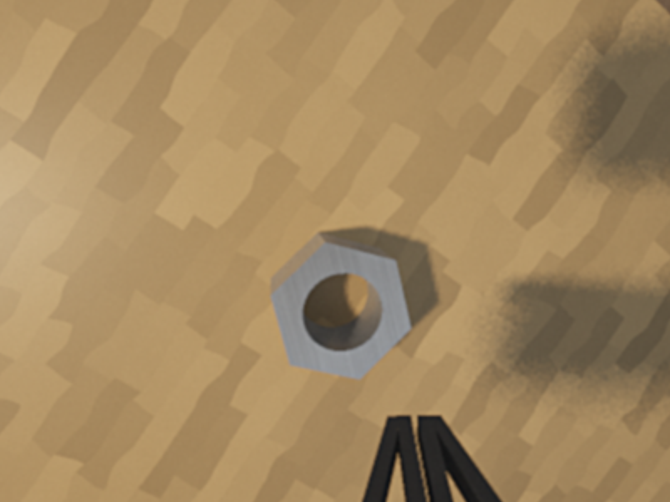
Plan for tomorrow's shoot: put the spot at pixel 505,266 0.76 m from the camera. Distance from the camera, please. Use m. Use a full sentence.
The spot at pixel 505,266 sits 0.16m from the camera.
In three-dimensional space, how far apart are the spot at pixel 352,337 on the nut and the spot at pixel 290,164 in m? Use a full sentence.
The Euclidean distance from the spot at pixel 352,337 on the nut to the spot at pixel 290,164 measures 0.059m.
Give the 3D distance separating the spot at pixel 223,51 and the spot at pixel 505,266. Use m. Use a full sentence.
The segment joining the spot at pixel 223,51 and the spot at pixel 505,266 has a length of 0.121m.
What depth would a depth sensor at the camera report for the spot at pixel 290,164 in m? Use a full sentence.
The distance from the camera to the spot at pixel 290,164 is 0.142m.
